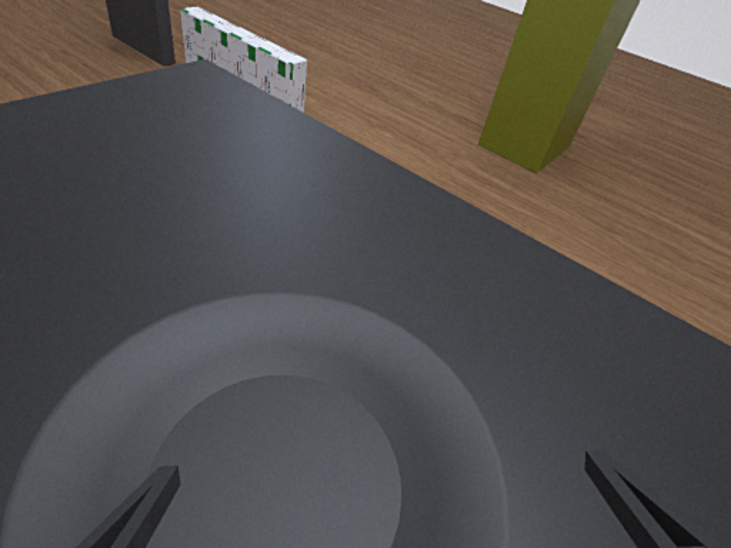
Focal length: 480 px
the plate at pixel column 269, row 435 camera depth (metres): 0.233
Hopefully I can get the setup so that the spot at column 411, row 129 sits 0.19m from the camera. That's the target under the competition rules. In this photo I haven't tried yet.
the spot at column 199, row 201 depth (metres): 0.362
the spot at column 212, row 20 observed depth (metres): 1.924
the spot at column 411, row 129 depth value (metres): 2.305
